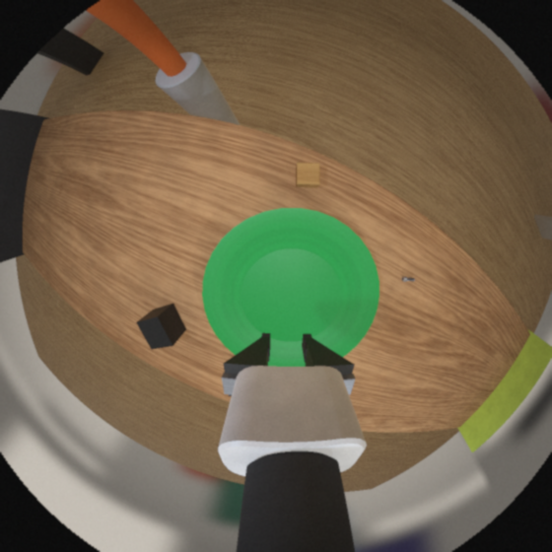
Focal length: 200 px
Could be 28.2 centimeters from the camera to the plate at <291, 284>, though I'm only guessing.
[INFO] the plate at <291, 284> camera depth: 29.8 centimeters
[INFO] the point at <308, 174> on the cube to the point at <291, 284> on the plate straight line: 15.5 centimeters
